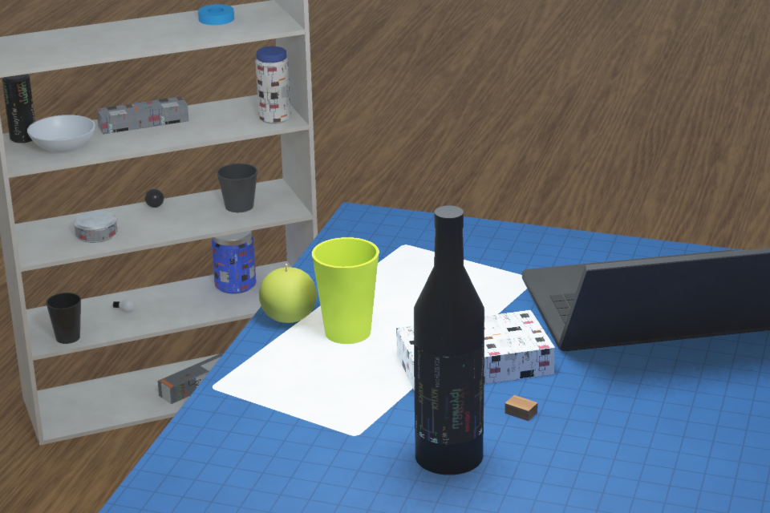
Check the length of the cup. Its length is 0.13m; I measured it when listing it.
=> 0.13m
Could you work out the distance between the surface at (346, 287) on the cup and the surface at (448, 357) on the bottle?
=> around 0.3m
